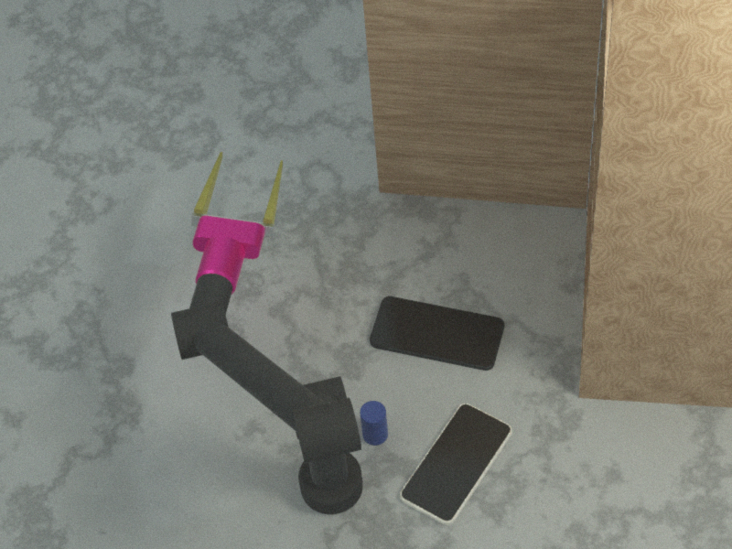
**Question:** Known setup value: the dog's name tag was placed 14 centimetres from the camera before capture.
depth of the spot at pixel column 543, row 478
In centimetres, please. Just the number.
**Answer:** 201

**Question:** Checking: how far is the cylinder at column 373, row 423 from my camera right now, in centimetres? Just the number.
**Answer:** 200

